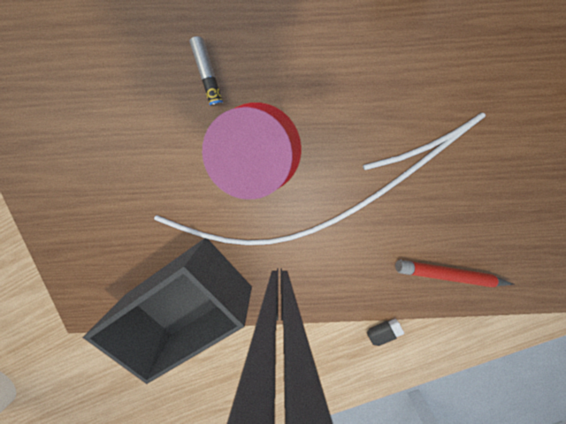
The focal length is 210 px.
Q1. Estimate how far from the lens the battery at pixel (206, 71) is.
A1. 15.9 cm

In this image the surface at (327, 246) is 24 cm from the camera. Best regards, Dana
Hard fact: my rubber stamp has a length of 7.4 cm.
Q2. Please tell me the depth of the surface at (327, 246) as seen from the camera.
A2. 24 cm

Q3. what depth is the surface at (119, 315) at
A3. 19.4 cm

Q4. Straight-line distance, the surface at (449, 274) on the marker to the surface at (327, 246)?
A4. 13.8 cm

